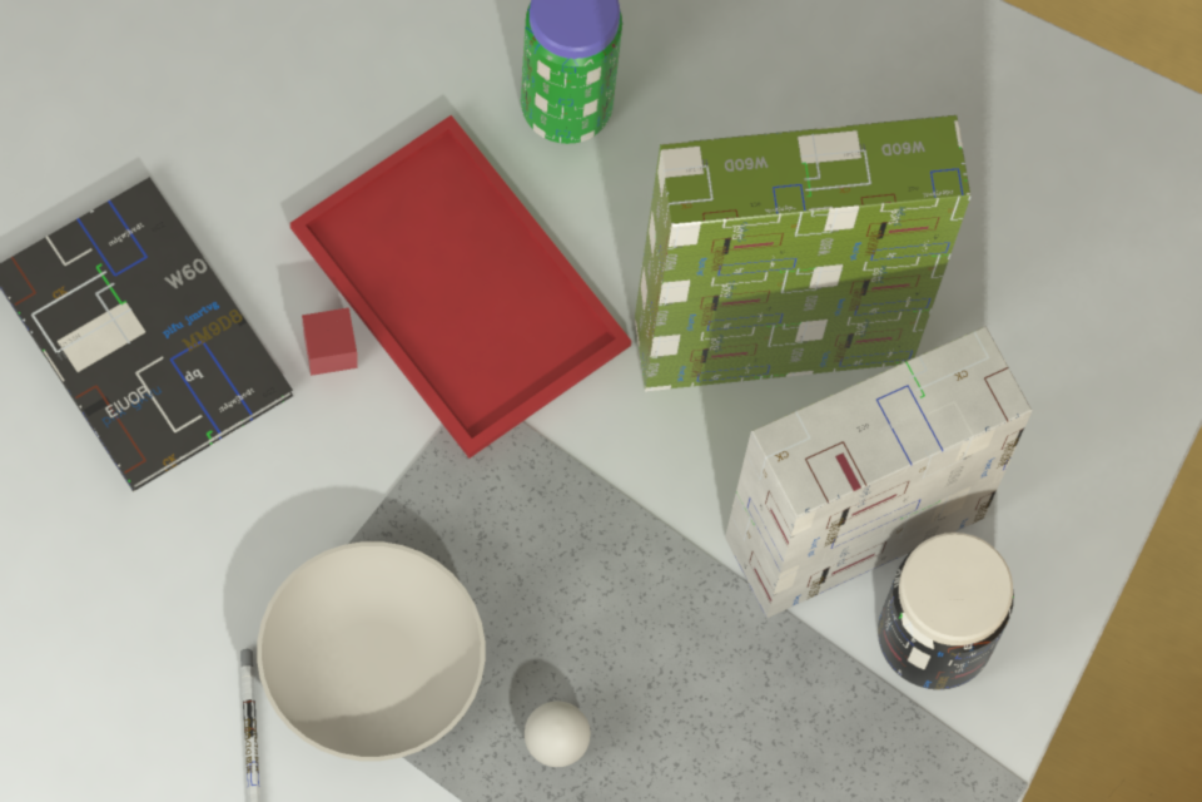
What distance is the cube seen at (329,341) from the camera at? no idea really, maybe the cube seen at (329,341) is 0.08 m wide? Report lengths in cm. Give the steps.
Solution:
Physical size ≈ 3.3 cm
Edge pixels: (305, 345), (353, 337)
Apparent size = √((353 - 305)² + (345 - 337)²) = 49 px
Focal length ≈ 3900 px
Distance from the camera = focal length × physical size / apparent size = 3900 × 3.3 / 49 = 262.7 cm
